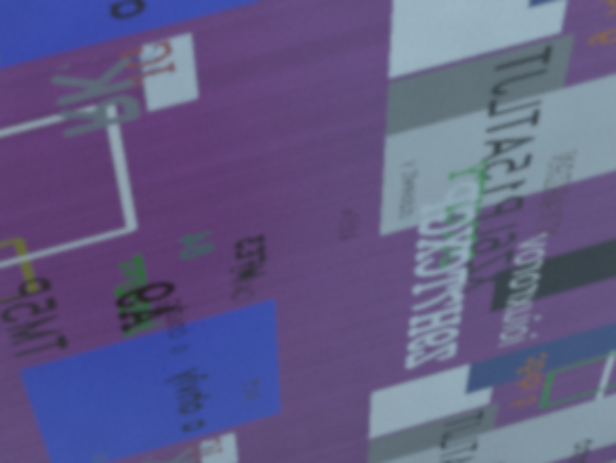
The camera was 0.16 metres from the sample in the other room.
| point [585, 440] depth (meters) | 0.486 |
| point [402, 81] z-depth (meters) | 0.308 |
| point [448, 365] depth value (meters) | 0.416 |
